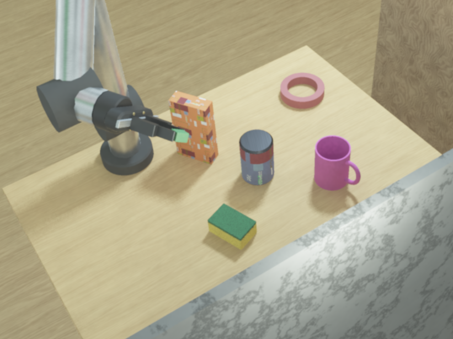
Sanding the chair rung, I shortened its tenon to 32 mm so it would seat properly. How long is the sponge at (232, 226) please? 94 mm
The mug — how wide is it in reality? 80 mm
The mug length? 119 mm
